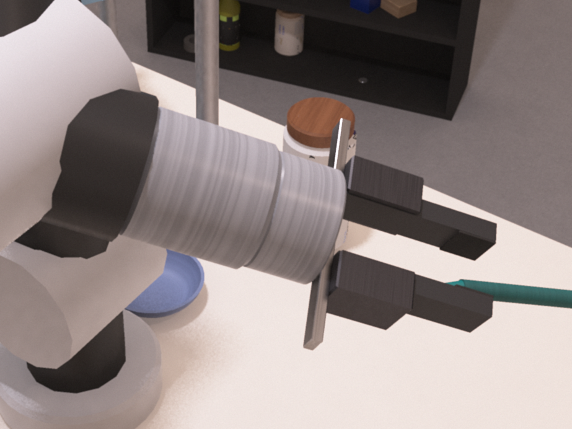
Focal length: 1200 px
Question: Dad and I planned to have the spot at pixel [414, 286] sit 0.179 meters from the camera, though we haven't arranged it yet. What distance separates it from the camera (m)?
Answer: 0.609 meters

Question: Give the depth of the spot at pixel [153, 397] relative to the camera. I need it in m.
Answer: 0.914 meters

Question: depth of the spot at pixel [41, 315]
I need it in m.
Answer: 0.811 meters

